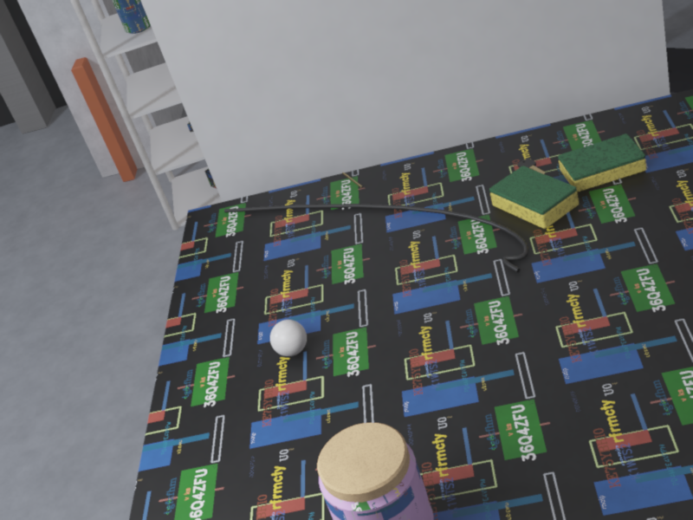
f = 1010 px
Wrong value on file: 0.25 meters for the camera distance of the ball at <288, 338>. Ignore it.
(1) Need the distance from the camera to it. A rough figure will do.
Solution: It's 1.17 meters away.
